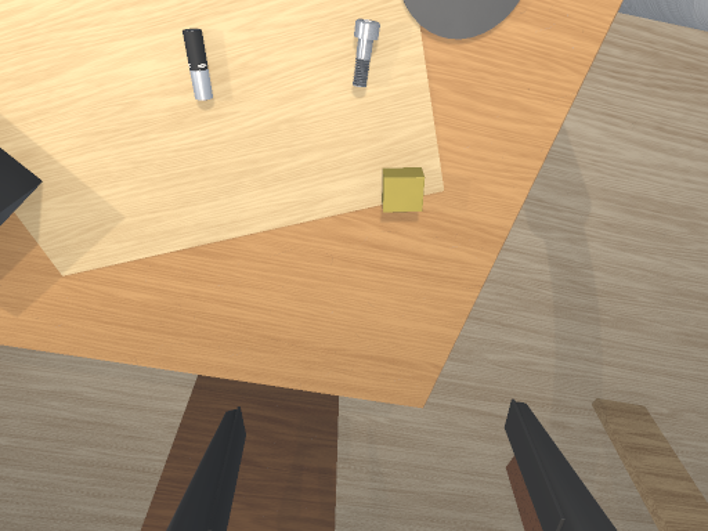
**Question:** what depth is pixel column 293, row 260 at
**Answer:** 47cm

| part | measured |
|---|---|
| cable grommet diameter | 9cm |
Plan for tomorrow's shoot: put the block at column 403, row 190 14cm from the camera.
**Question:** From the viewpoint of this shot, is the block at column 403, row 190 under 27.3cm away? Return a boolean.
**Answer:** false

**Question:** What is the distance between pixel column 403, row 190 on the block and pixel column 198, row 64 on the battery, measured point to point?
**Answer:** 19.2cm

